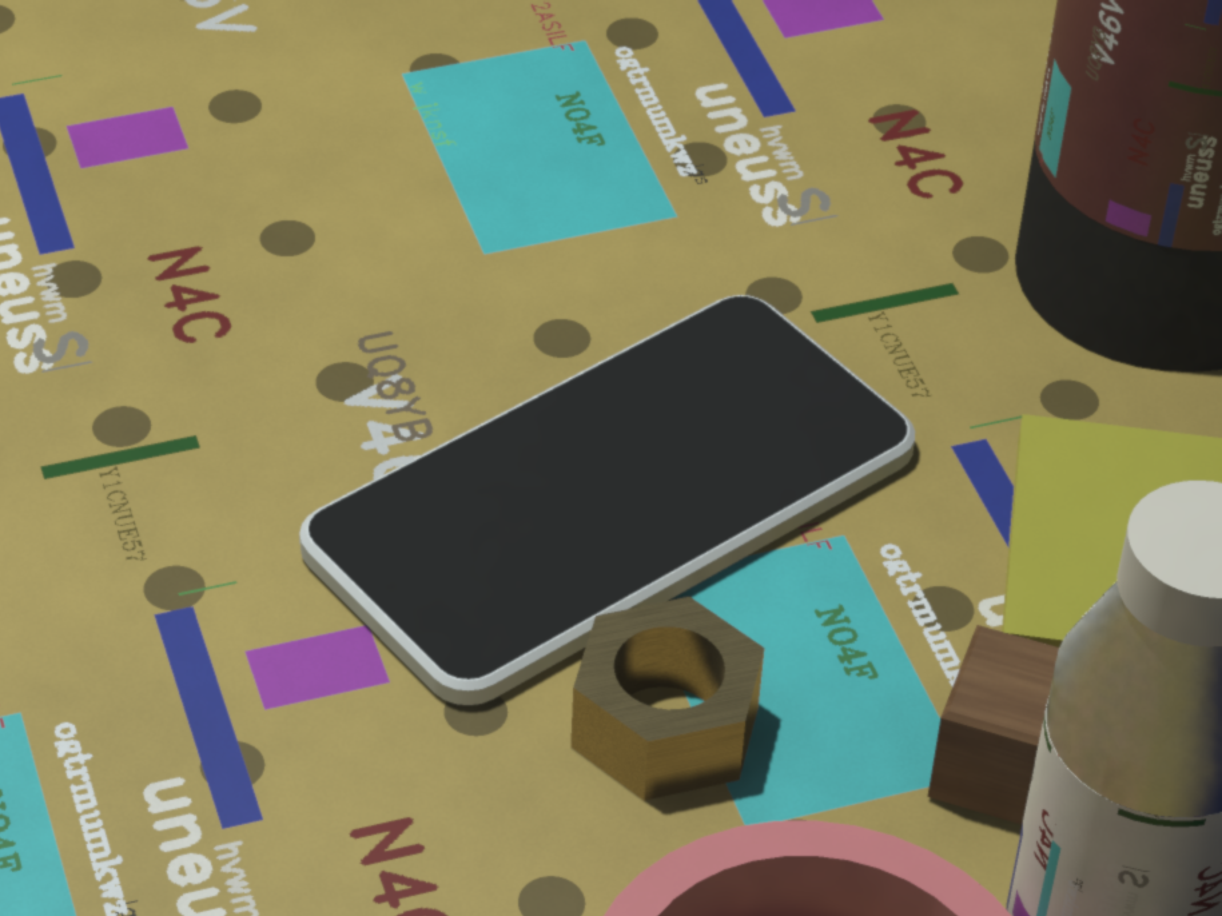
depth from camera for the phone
Around 788 millimetres
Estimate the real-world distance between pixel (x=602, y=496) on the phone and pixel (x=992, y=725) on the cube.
Around 122 millimetres
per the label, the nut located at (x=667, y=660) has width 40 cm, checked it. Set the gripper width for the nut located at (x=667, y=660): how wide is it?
I think there's been a mix-up: it looks like 40 millimetres, not 40 cm.
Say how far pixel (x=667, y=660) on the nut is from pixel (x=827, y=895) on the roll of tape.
Around 75 millimetres
